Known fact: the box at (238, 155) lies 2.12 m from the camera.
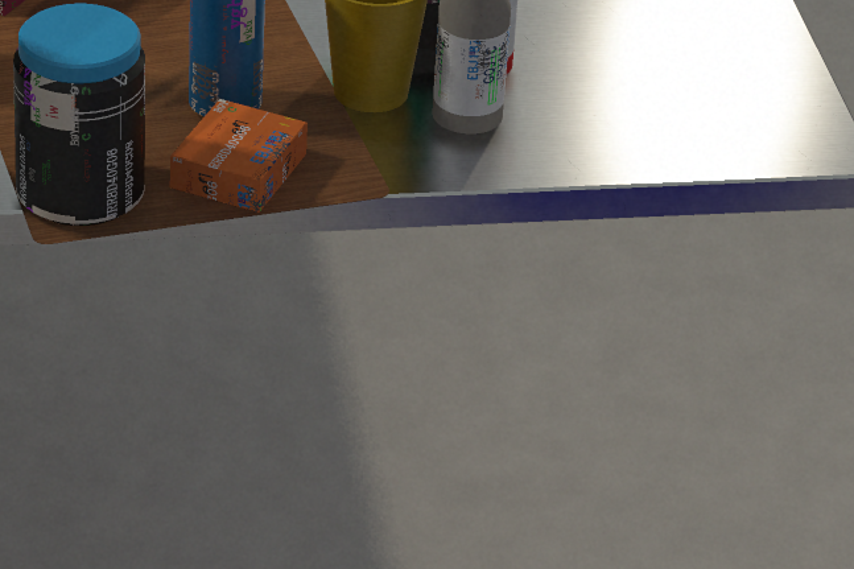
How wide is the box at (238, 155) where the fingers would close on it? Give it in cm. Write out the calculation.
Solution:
Depth ≈ 212.0 cm (from the question)
Edge pixels: (185, 140), (291, 170)
Apparent size = √((291 - 185)² + (170 - 140)²) = 110 px
Focal length ≈ 3070 px
Actual size = depth · apparent size / focal length = 212.0 · 110 / 3070 = 7.6 cm
